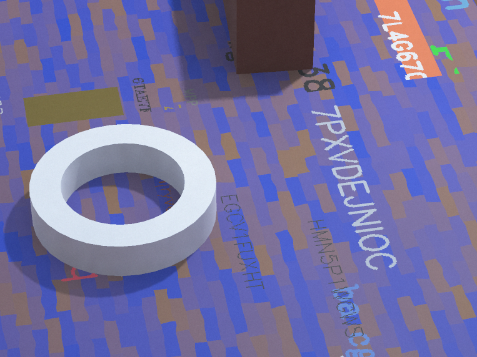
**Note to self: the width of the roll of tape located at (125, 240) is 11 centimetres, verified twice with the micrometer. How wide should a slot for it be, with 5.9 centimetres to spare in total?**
16.9 centimetres

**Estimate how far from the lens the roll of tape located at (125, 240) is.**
99.5 centimetres

